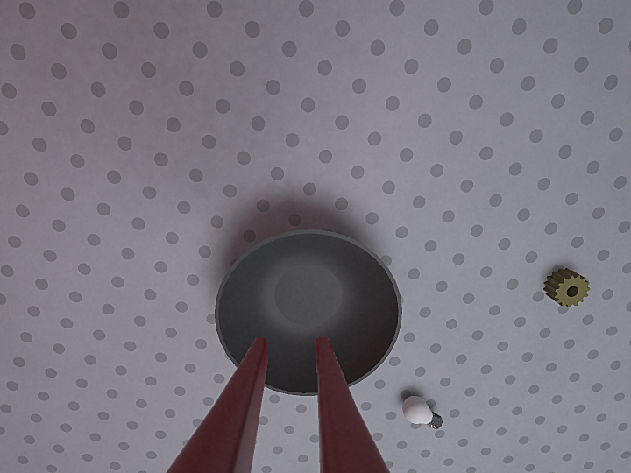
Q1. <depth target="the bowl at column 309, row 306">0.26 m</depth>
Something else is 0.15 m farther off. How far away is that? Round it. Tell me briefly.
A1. That would be 0.41 m.

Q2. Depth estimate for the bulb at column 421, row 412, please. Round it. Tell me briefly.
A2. The z-distance from the camera to the bulb at column 421, row 412 is 0.27 m.

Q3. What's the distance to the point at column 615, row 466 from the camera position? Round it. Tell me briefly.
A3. The camera sees the point at column 615, row 466 at a depth of 0.32 m.

